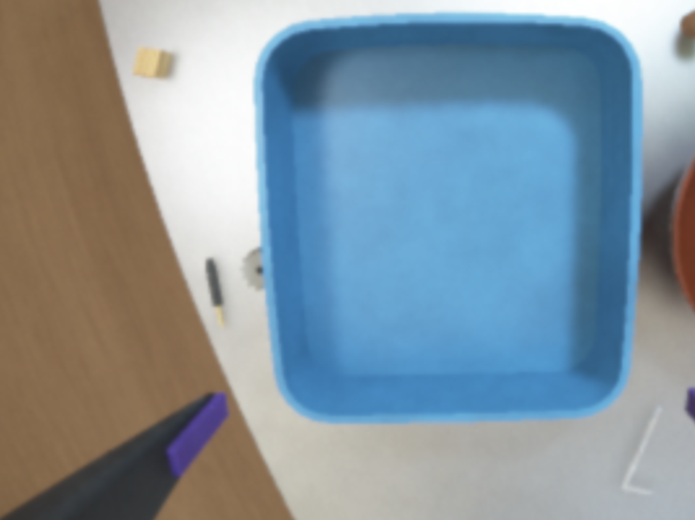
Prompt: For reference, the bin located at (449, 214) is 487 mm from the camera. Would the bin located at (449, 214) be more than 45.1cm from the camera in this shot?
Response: Yes

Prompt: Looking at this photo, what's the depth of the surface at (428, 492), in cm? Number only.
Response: 54.1

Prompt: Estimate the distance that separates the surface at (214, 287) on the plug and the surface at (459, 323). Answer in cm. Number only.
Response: 22.4

